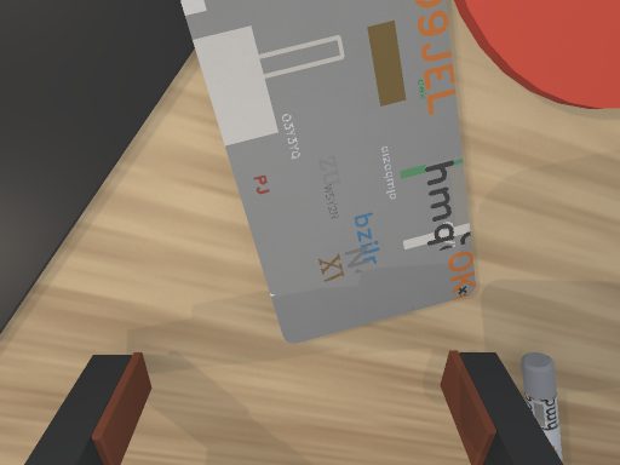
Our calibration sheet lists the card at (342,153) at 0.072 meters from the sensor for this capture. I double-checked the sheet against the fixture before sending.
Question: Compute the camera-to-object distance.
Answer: 0.072 meters.

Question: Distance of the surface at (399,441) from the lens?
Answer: Approximately 0.099 meters.

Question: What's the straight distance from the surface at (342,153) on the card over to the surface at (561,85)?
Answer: Approximately 0.044 meters.

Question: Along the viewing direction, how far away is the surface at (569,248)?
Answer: Approximately 0.087 meters.

